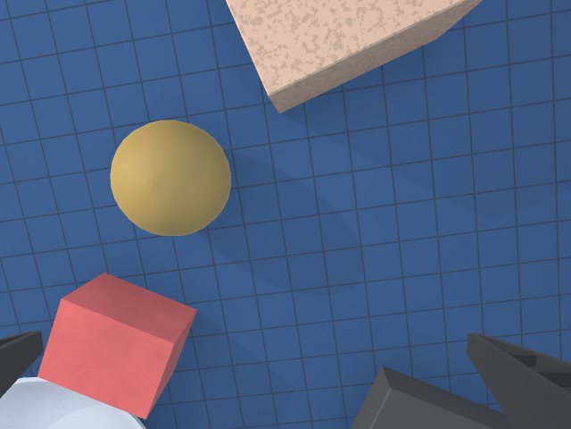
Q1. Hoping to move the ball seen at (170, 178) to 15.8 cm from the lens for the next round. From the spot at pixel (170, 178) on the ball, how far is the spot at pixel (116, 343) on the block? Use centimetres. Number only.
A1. 11

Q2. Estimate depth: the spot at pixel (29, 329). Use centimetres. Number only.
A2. 27.3

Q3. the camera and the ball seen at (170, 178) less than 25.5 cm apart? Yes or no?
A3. Yes

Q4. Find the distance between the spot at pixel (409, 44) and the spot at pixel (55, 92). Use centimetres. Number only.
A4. 22.3

